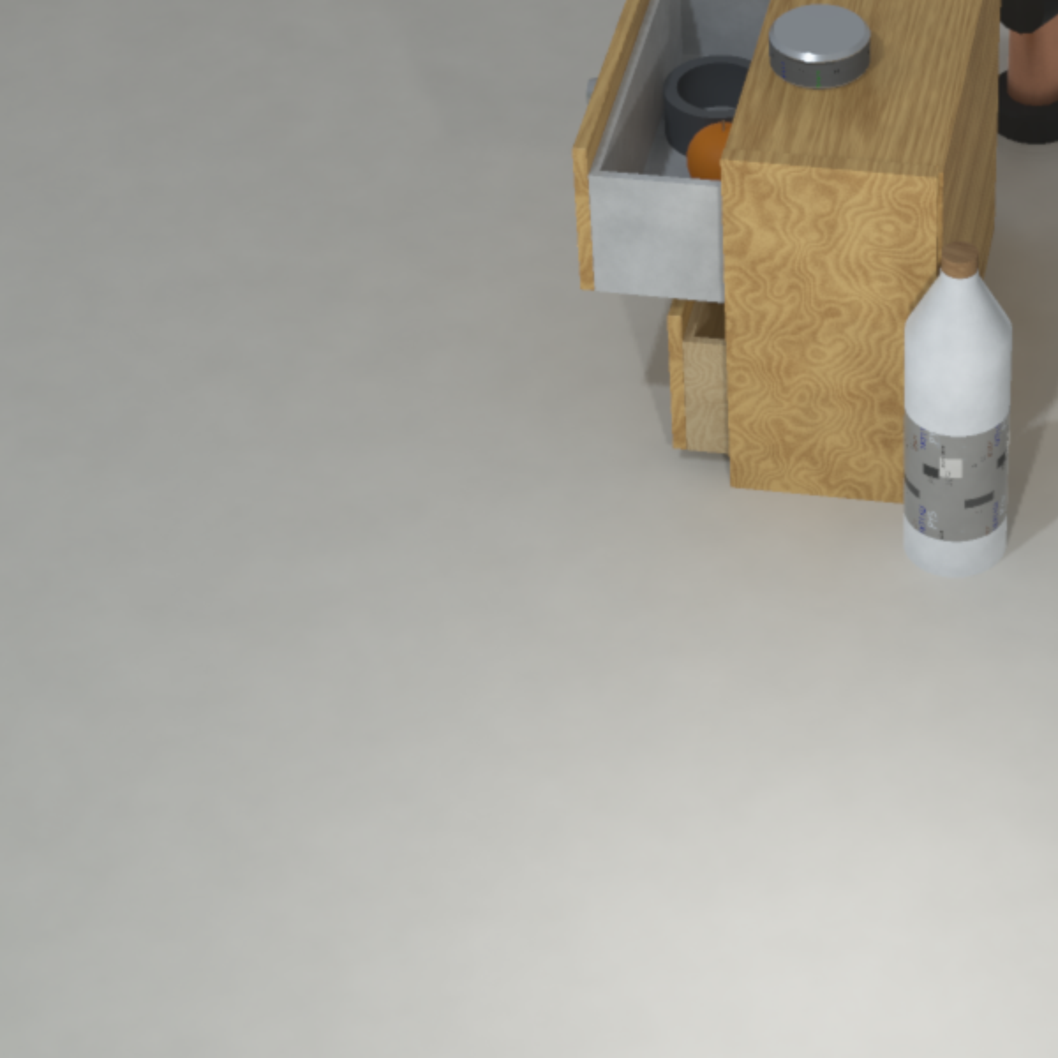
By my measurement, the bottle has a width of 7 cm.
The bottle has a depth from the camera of 253 cm.
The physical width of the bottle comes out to 7 cm.
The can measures 7 cm across.
